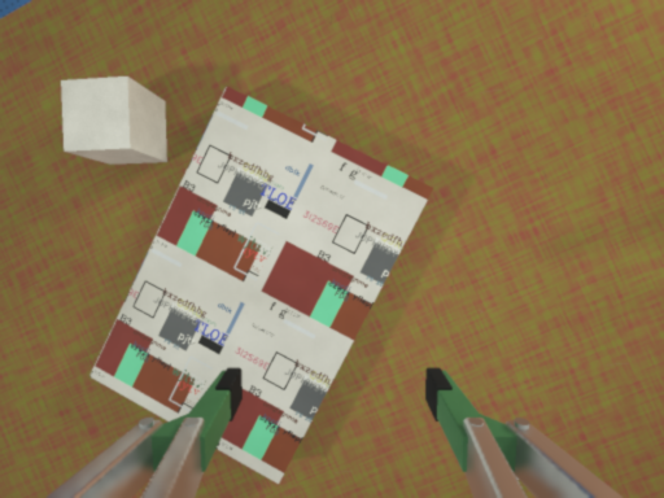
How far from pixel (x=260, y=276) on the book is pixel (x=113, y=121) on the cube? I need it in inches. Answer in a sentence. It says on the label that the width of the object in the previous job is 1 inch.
It's about 5.6 inches.
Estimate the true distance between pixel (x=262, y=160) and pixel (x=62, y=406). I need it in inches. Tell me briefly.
Estimated: 10.5 inches.
